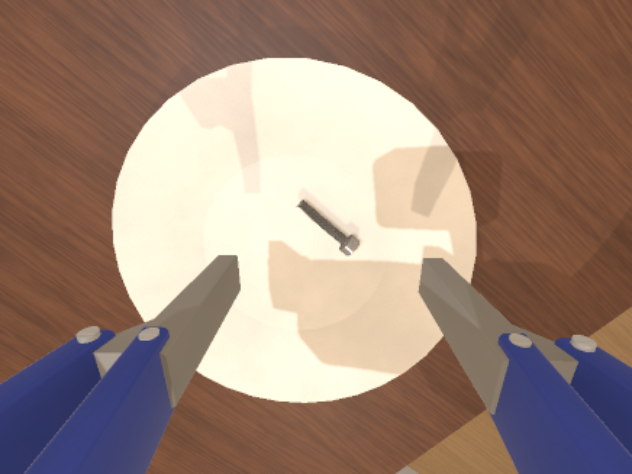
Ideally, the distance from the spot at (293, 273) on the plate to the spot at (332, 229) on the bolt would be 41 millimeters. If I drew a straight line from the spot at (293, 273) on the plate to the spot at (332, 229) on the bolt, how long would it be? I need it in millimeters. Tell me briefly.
approx 39 millimeters
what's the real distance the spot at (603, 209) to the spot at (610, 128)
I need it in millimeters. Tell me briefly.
Estimated: 43 millimeters.
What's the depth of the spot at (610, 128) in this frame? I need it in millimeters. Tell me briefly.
146 millimeters or so.
